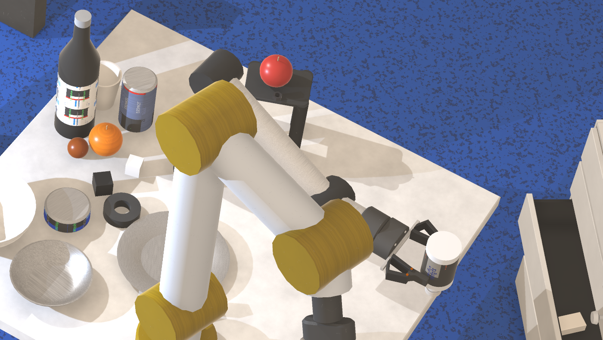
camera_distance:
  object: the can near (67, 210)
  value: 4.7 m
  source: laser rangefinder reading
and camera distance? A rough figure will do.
4.7 m

